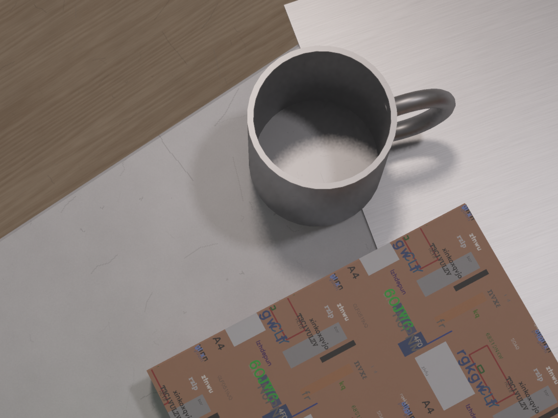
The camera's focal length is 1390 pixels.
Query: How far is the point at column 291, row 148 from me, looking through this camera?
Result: 76.7 centimetres.
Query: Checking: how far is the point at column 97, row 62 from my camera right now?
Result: 142.8 centimetres.
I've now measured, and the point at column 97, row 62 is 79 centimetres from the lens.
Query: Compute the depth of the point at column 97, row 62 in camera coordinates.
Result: 79 centimetres.
